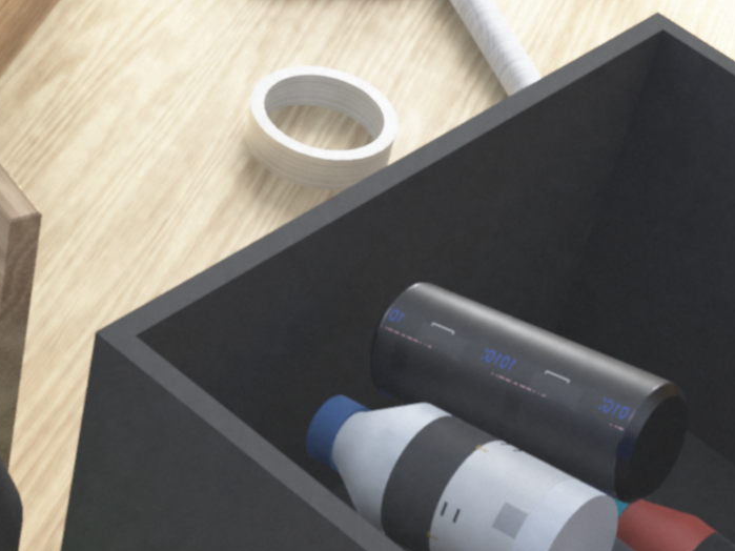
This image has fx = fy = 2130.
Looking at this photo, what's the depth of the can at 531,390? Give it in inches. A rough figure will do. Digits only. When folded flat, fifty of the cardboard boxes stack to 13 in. 34
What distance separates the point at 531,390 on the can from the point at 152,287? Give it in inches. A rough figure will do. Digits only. 15
